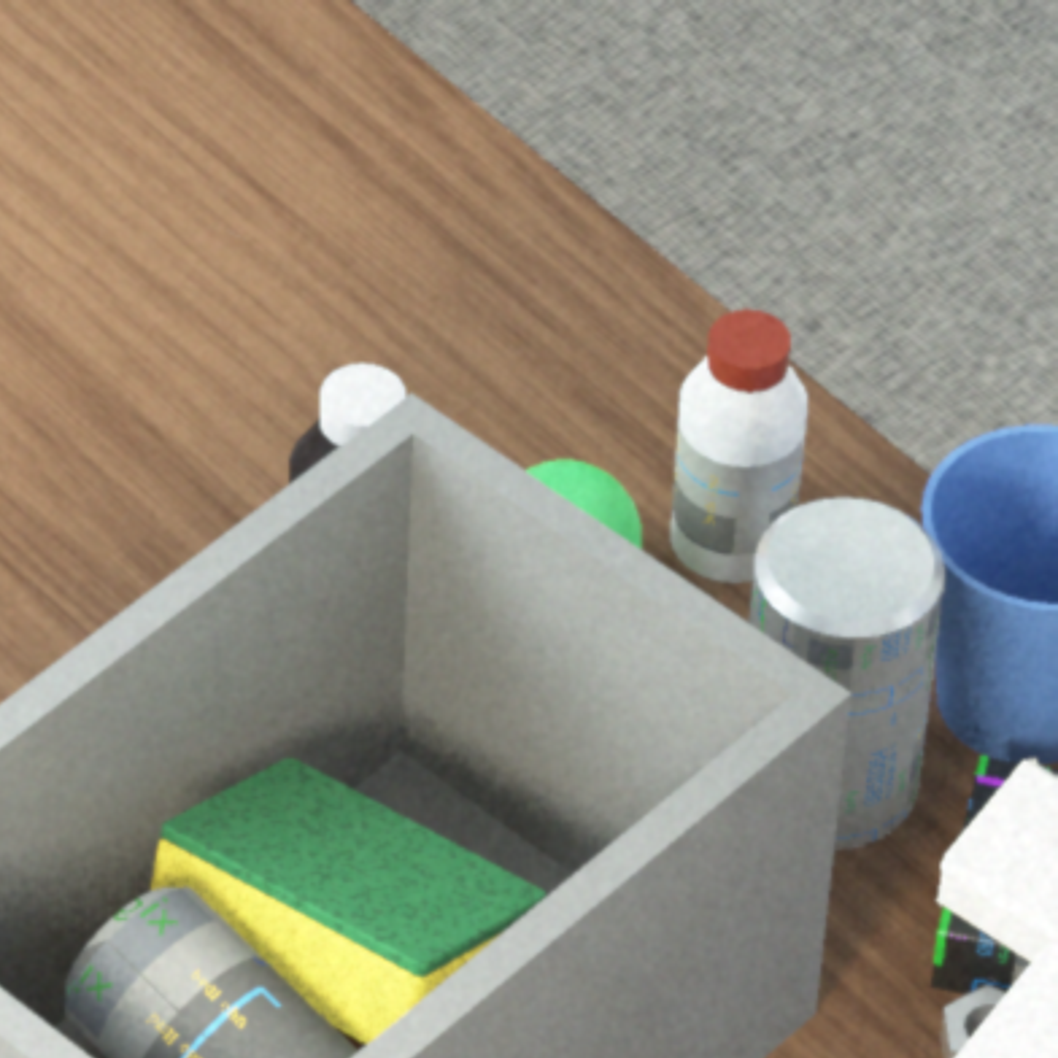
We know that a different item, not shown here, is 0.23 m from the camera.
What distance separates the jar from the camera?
2.24 m

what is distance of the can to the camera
2.35 m

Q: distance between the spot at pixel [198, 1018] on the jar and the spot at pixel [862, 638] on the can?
0.28 m

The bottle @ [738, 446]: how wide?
0.05 m

